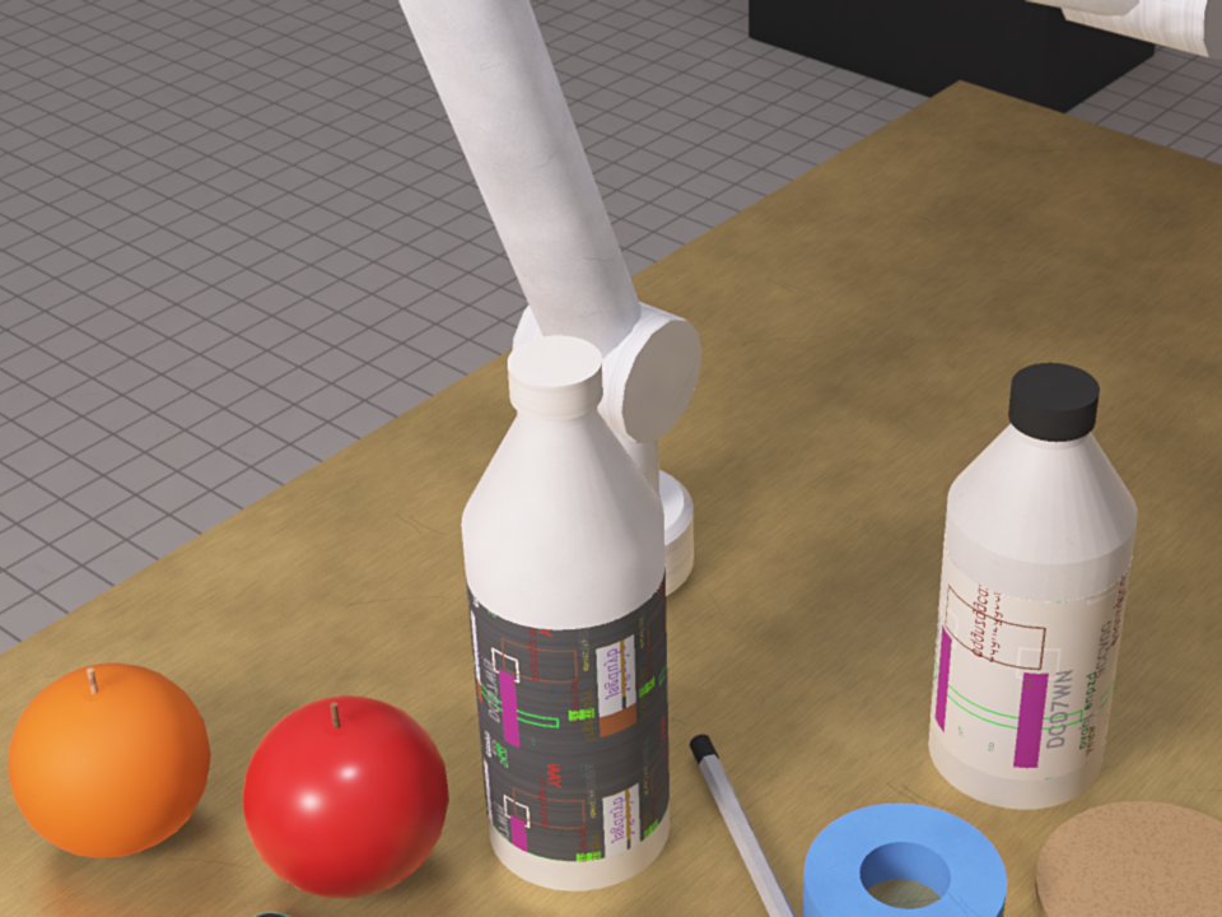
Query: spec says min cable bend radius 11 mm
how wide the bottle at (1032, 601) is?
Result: ~65 mm
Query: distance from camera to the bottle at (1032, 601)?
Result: ~732 mm
